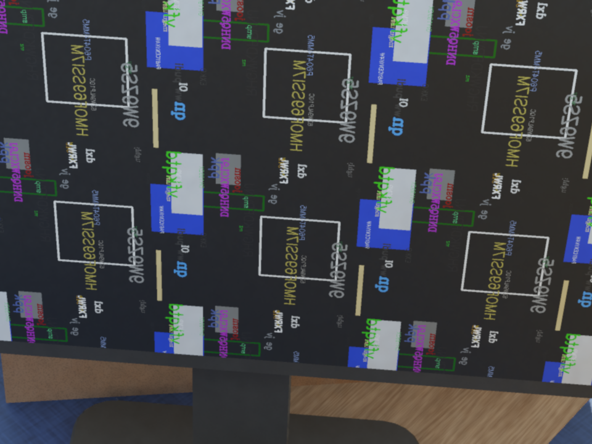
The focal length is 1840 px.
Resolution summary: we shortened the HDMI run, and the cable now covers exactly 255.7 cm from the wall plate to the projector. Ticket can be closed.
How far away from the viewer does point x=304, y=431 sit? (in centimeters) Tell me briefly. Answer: 116 cm, roughly.
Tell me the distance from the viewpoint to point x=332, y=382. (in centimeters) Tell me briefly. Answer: Roughly 120.4 cm.
